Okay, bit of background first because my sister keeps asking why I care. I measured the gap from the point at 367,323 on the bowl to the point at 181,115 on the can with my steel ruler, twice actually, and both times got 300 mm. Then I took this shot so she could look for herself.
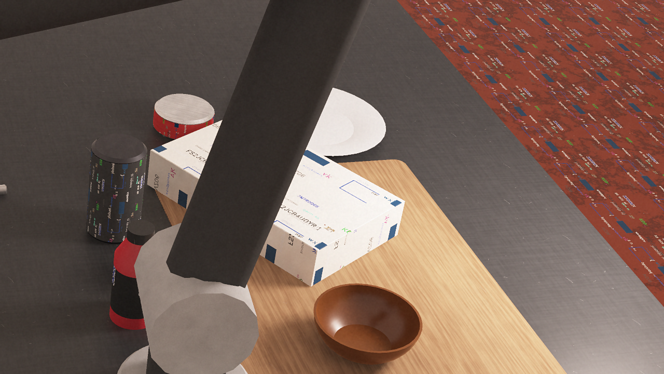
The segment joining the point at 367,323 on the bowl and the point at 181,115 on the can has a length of 300 mm.
